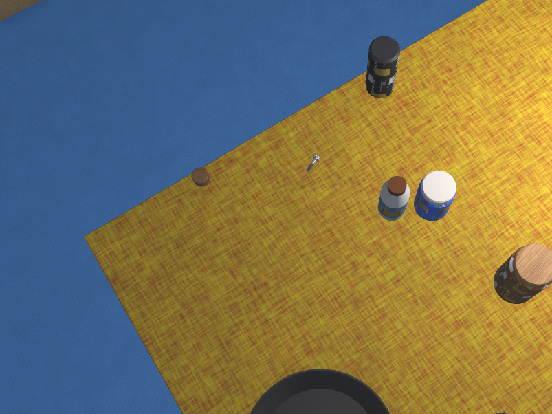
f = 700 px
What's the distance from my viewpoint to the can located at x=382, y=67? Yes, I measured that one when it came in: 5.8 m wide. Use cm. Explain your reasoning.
5.8 m can't be right, so I'll go by the picture.
True span ≈ 5.1 cm
Edges: (367, 65), (396, 68)
Apparent span = √((396 - 367)² + (68 - 65)²) = 29 px
Depth = focal length · true span / apparent span = 700 · 5.1 / 29 = 123.1 cm
